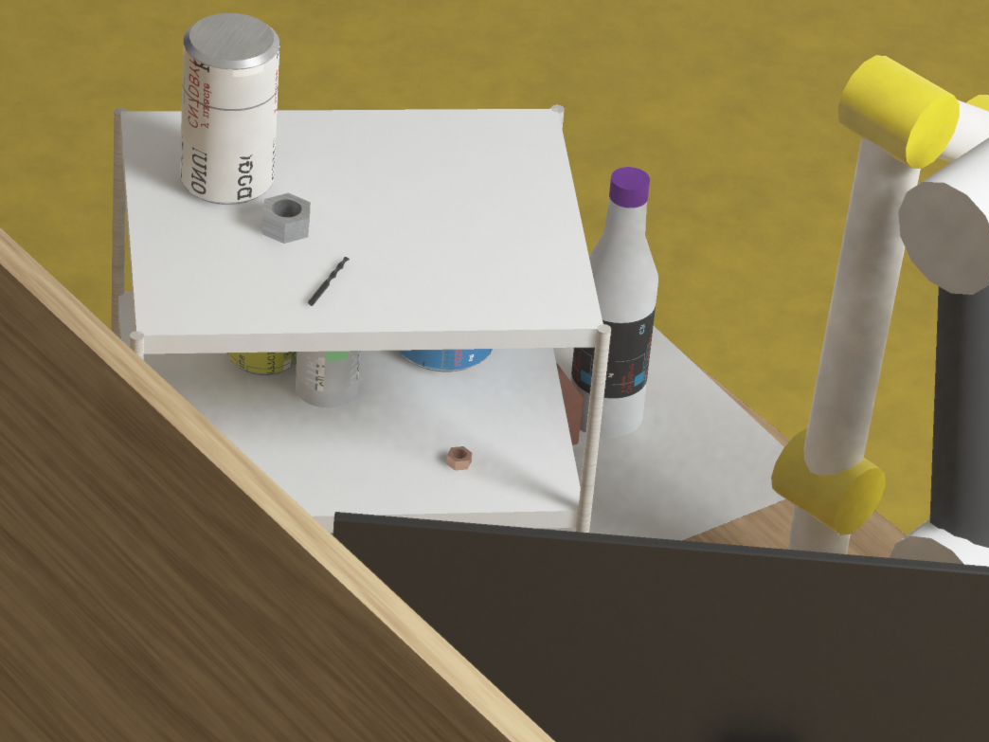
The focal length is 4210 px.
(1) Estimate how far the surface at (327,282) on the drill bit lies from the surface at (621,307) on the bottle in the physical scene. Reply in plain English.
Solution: Going straight from the surface at (621,307) on the bottle to the surface at (327,282) on the drill bit covers 42cm.
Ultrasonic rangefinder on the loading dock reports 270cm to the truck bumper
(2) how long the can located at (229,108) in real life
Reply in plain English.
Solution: Along its longest axis, the can located at (229,108) measures 13cm.
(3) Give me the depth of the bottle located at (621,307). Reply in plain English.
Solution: The camera is separated from the bottle located at (621,307) by 324cm.
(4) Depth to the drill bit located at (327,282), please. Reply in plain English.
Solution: The distance between the lens and the drill bit located at (327,282) is 288cm.
